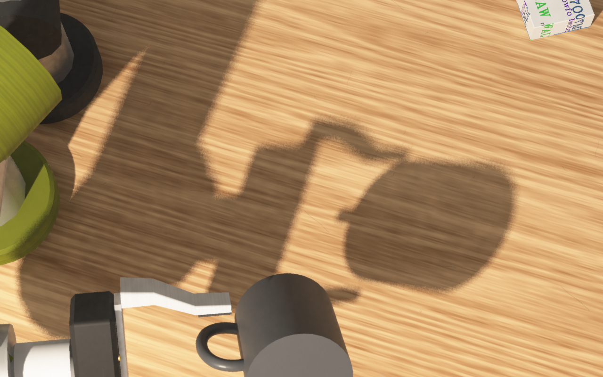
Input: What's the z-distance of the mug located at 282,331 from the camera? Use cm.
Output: 98.1cm
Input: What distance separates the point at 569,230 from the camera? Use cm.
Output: 127.1cm
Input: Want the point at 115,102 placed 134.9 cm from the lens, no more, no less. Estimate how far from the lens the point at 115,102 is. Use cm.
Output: 133.6cm
